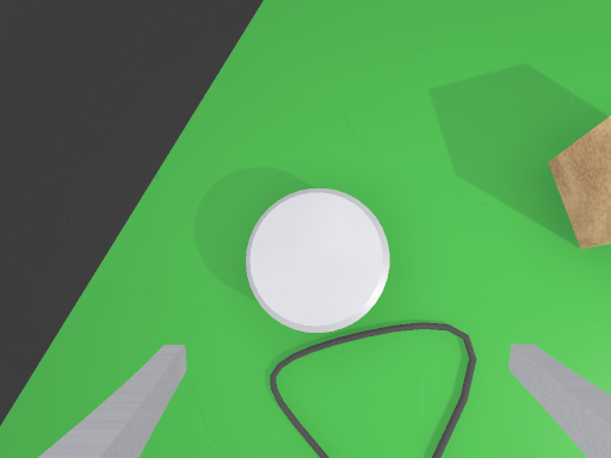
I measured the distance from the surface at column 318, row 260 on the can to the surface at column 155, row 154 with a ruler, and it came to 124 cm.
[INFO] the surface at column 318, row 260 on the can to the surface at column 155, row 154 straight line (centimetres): 124
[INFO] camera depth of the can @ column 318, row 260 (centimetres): 25
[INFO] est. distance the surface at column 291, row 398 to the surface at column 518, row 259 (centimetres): 21
